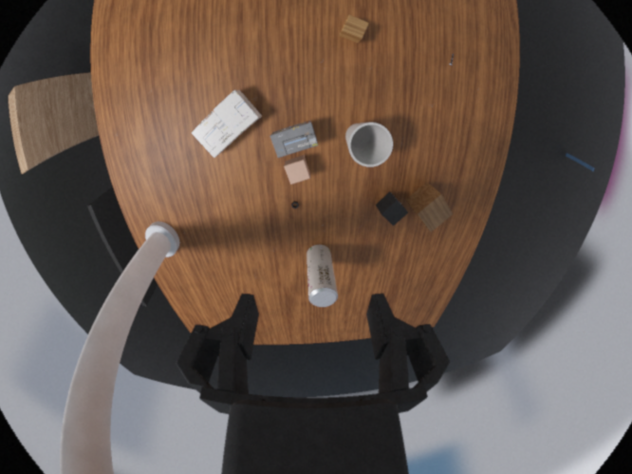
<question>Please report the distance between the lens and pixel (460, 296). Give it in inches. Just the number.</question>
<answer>78.8</answer>
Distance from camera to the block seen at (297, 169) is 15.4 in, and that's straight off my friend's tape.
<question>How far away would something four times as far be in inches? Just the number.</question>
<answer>61.6</answer>
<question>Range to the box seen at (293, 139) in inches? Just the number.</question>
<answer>13.9</answer>
